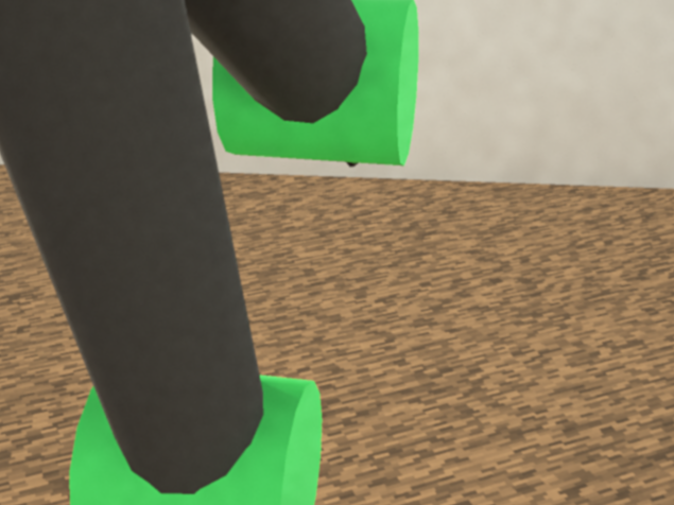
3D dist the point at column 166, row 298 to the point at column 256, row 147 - 0.184 meters
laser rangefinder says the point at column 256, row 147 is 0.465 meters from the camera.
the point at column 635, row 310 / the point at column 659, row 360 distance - 0.248 meters
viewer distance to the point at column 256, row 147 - 0.465 meters
